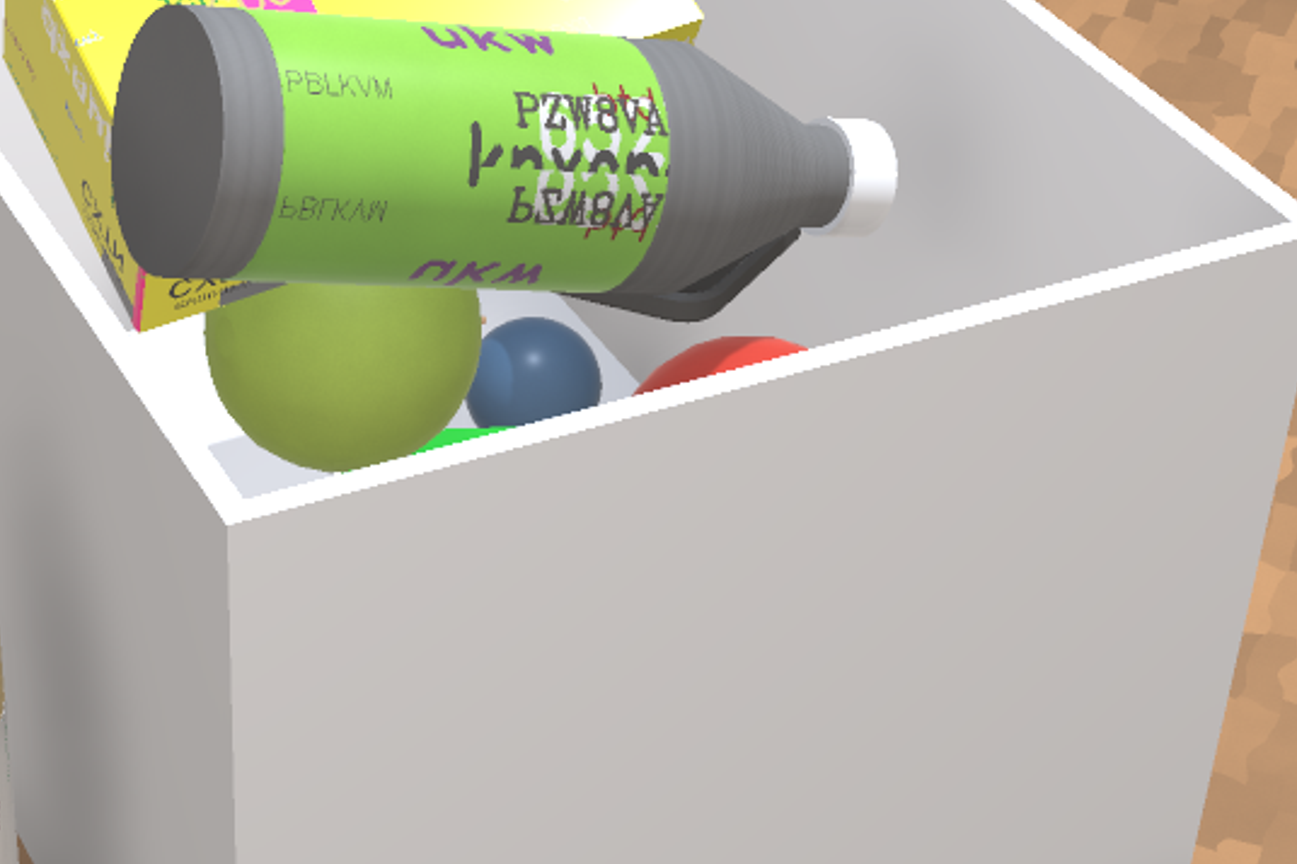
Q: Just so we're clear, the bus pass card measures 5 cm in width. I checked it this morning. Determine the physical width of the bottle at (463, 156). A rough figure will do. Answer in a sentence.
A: I'd say 6 cm.
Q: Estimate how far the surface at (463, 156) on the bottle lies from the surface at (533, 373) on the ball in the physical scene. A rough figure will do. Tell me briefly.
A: 25 cm
